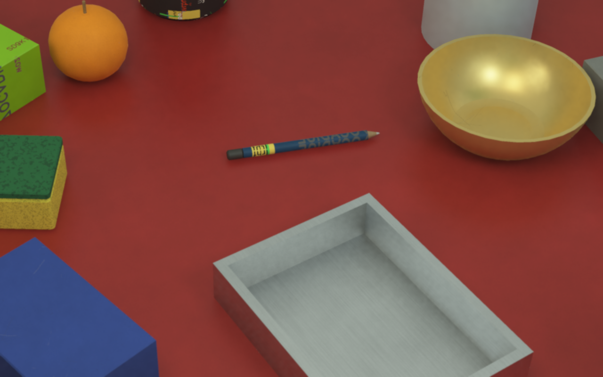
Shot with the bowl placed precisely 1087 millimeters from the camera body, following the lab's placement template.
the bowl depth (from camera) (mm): 1087
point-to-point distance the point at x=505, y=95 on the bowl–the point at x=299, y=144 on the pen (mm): 207
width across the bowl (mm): 152
